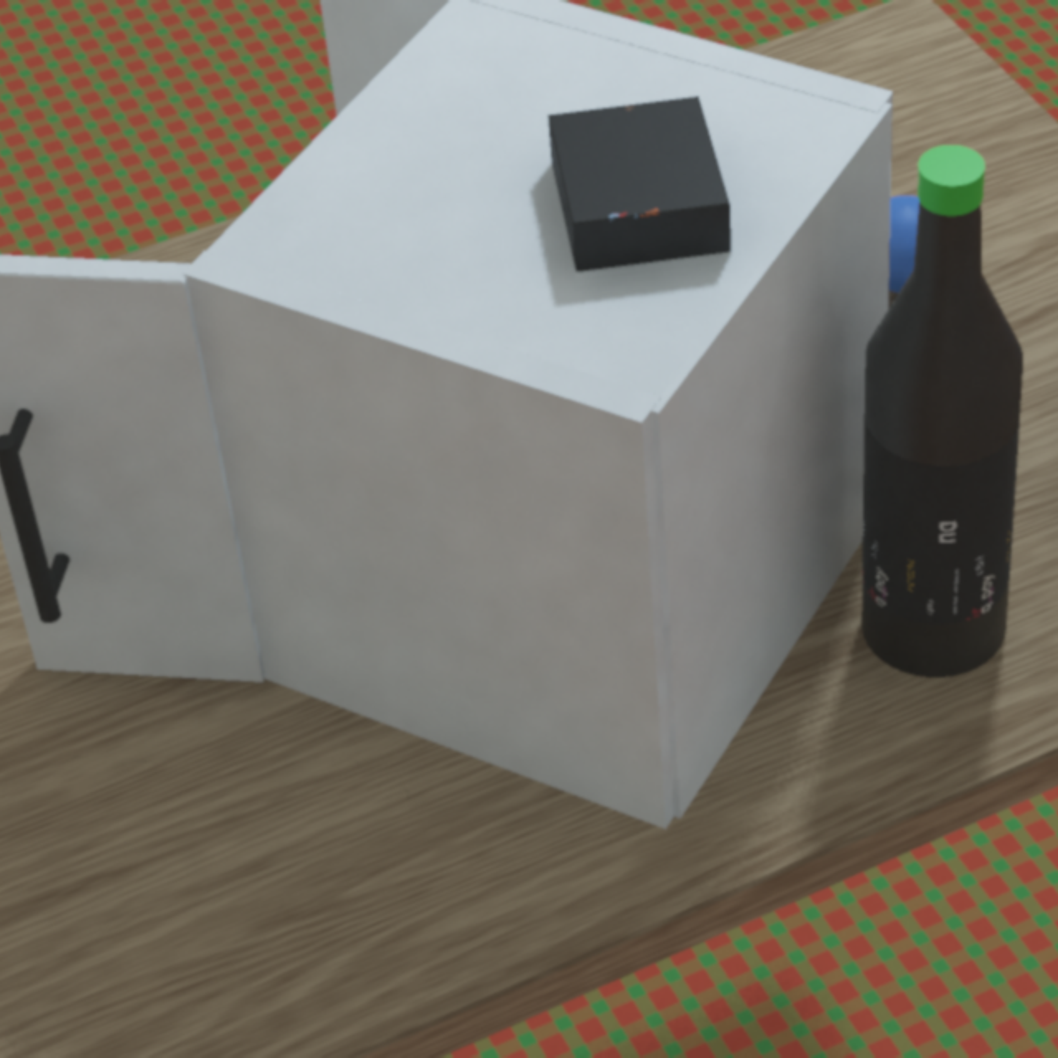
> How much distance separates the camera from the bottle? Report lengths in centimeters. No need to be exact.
139
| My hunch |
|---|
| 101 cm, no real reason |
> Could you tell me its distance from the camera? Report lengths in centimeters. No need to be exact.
139
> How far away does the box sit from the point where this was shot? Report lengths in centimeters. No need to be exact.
132
